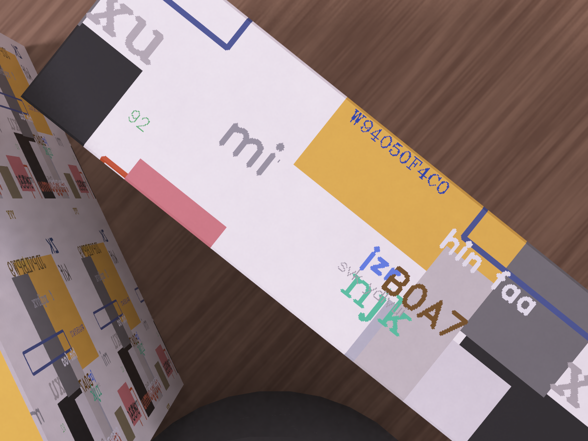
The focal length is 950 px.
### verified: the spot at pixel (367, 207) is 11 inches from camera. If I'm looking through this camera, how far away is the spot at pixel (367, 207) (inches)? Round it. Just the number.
11

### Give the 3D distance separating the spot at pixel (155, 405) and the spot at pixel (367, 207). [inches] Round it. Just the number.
6

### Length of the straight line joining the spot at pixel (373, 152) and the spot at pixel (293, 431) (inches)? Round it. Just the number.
5

